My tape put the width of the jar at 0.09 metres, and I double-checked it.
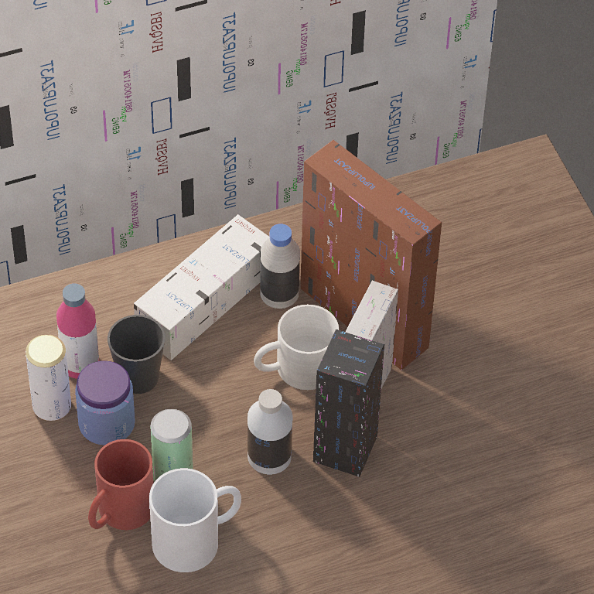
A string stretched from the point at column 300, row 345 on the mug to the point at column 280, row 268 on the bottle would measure 0.13 metres.
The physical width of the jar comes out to 0.09 metres.
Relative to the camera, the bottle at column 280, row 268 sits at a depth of 3.9 metres.
